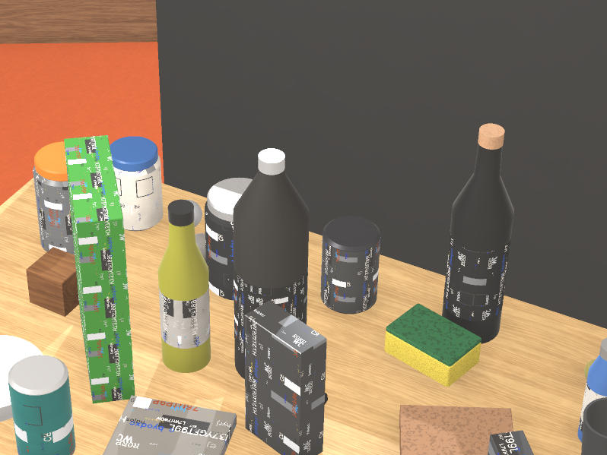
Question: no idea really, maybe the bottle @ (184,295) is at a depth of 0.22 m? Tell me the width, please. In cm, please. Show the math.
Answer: Depth ≈ 187.9 cm
Opposite edges: (159, 287), (208, 285)
Size in pixels = √((208 - 159)² + (287 - 285)²) = 49 px
Focal length ≈ 1580 px
Actual size = depth × size in pixels / focal length = 187.9 × 49 / 1580 = 5.8 cm
